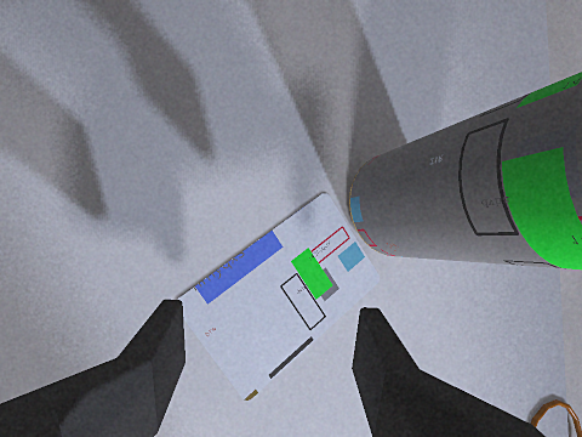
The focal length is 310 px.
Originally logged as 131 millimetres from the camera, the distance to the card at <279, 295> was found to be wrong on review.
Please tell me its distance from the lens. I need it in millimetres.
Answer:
140 millimetres
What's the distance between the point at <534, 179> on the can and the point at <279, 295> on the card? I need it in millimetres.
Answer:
100 millimetres
